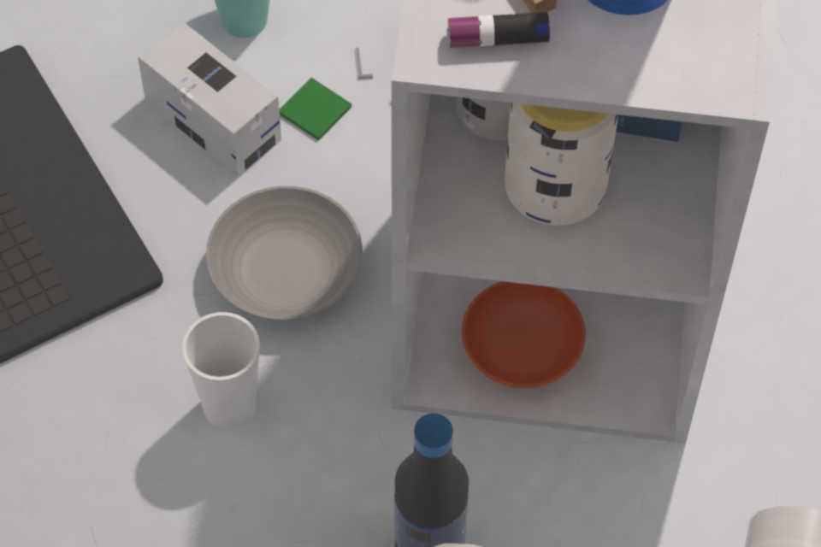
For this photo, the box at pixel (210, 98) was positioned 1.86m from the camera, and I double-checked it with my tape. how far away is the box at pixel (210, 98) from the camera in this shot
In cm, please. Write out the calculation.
Depth = 186.0 cm (from the question)
No estimate is needed, so the answer is 186.0 cm.
